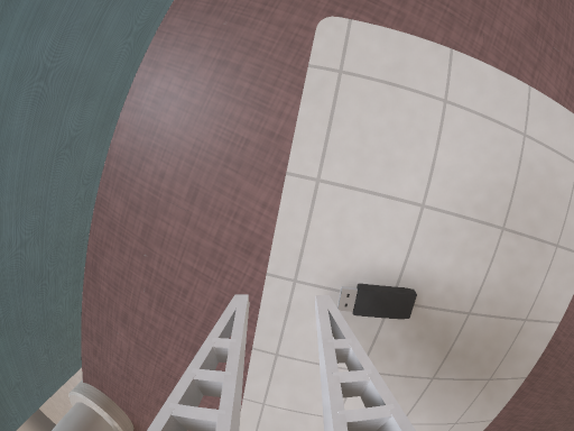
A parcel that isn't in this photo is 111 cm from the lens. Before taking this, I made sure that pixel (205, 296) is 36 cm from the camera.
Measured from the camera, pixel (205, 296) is 36 cm away.
